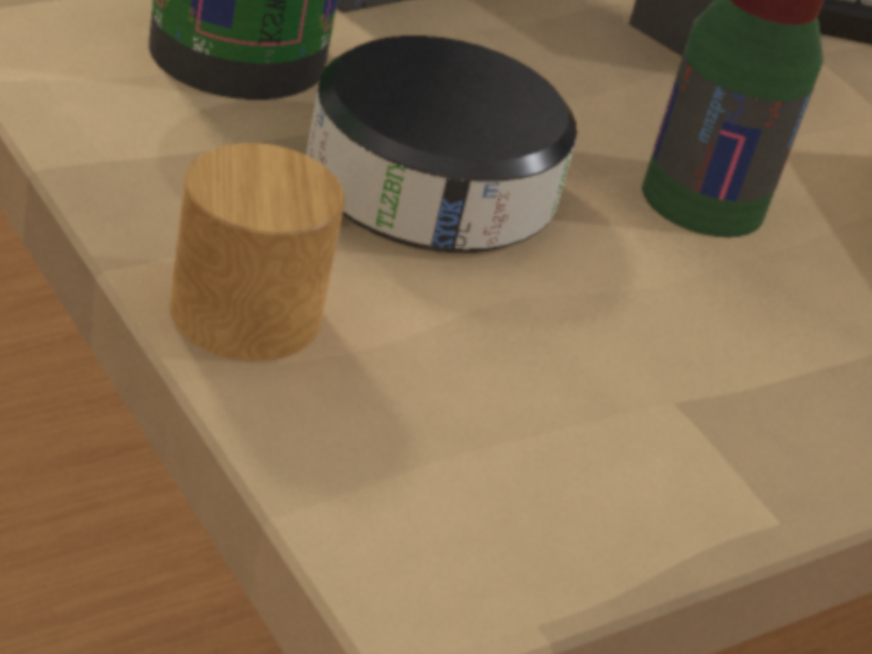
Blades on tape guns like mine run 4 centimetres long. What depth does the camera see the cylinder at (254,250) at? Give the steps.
Actual size ~ 6.1 cm
Endpoints: (243, 360), (270, 145)
Apparent size = sqrt((270 - 243)**2 + (360 - 145)**2) = 217 px
Focal length ~ 1670 px
Depth = focal length * actual size / apparent size = 1670 * 6.1 / 217 = 46.9 cm
